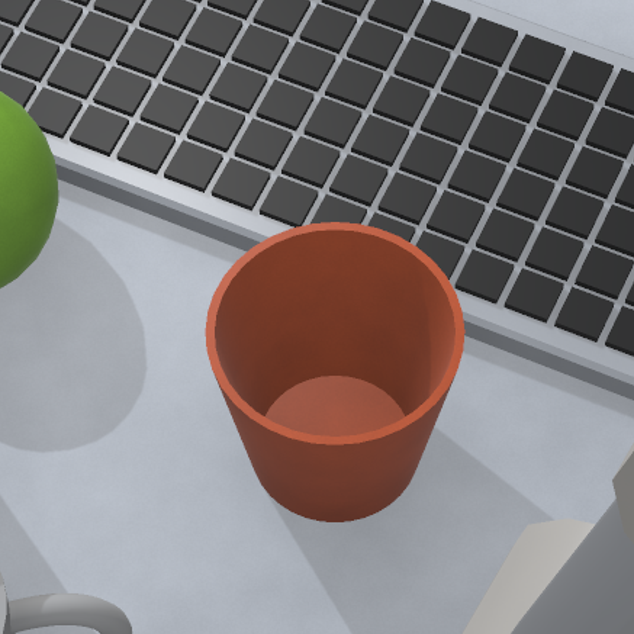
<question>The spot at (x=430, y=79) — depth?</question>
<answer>1.069 m</answer>
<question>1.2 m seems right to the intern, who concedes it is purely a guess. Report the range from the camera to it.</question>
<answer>1.069 m</answer>
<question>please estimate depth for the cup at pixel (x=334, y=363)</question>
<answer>1.014 m</answer>
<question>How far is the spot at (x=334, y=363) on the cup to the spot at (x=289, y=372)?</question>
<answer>0.016 m</answer>
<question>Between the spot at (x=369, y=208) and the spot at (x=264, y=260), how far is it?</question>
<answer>0.092 m</answer>
